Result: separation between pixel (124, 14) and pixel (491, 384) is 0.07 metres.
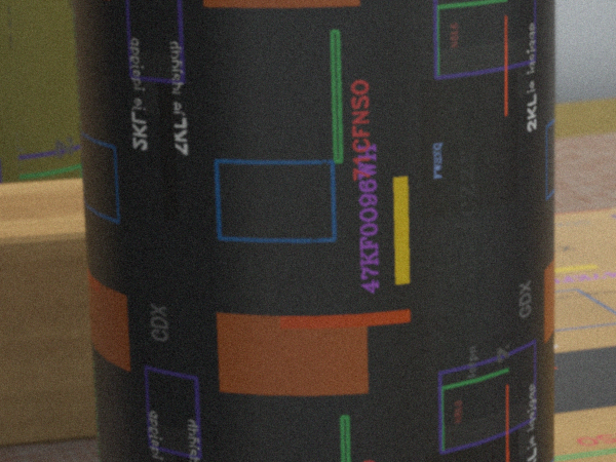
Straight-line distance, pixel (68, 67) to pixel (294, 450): 0.27 metres.
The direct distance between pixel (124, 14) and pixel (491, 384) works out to 0.07 metres.
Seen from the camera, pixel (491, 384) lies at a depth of 0.26 metres.
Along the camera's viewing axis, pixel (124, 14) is 0.25 metres out.
